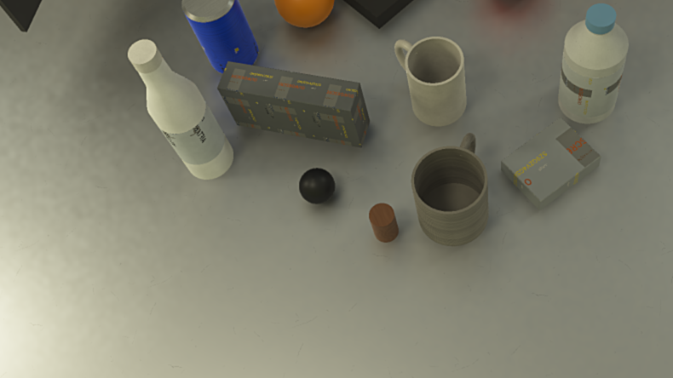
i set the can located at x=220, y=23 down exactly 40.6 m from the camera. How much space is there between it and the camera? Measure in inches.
40.6 m can't be right. It looks like about 40.6 in.

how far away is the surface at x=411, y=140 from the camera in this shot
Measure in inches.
41 in

